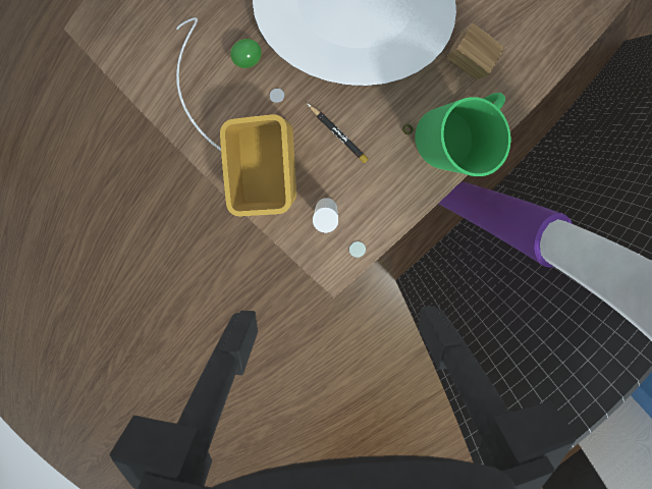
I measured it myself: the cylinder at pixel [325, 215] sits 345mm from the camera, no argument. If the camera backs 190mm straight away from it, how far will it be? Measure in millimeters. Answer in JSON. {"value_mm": 535}
